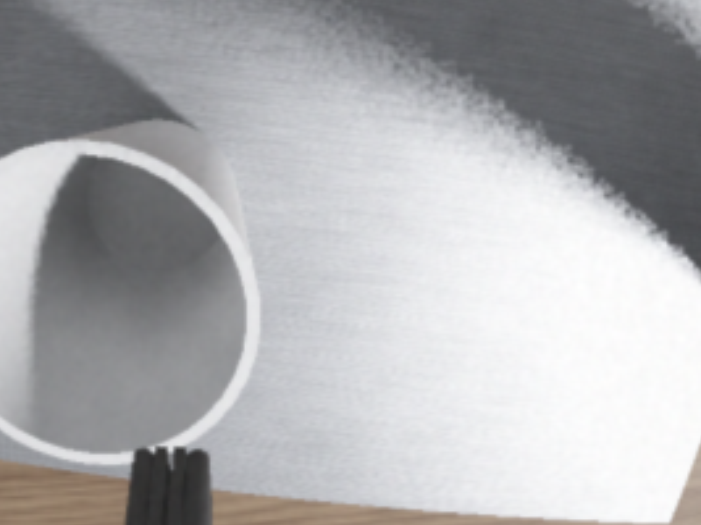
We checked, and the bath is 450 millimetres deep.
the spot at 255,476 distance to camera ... 328 millimetres
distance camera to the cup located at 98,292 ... 264 millimetres
